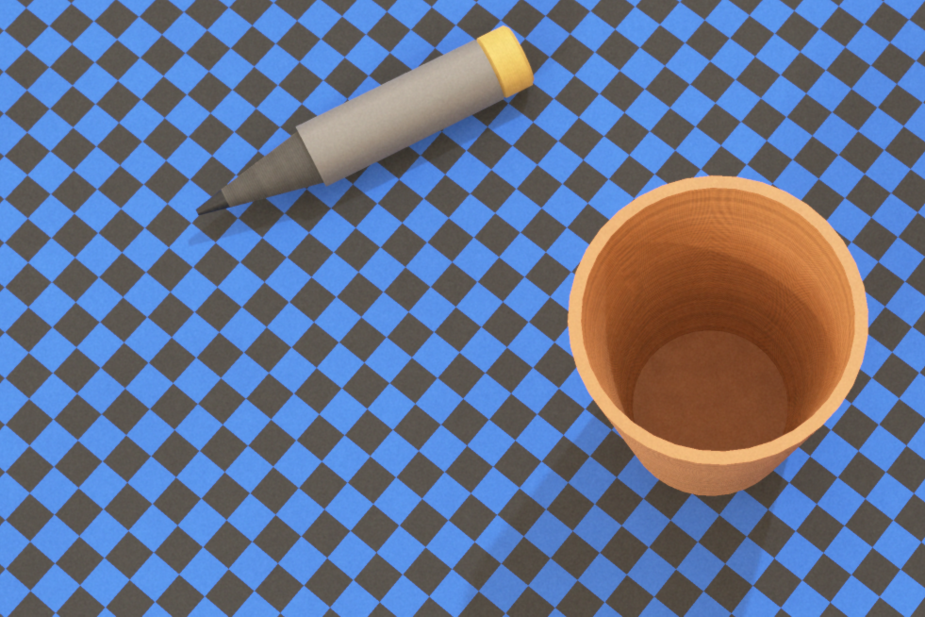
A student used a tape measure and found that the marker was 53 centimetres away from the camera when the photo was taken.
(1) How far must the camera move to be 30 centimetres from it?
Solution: 23 centimetres
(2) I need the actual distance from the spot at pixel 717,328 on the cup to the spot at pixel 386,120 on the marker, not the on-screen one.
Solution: 10.8 centimetres
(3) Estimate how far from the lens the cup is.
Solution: 52.3 centimetres
